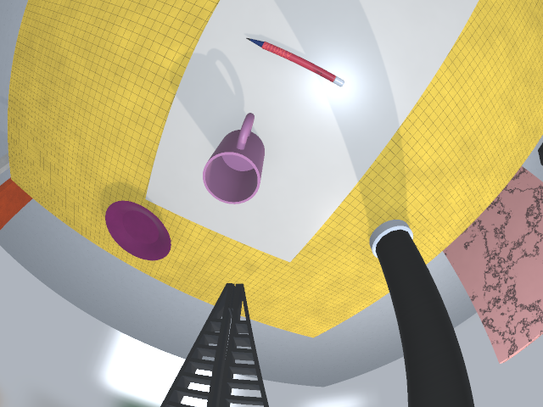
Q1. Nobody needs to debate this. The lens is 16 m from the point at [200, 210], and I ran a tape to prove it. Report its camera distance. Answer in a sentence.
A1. It looks closer to 15.9 inches, so I'd double-check that 16 m.

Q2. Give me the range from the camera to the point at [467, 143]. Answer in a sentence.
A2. The camera is 12.1 inches from the point at [467, 143].

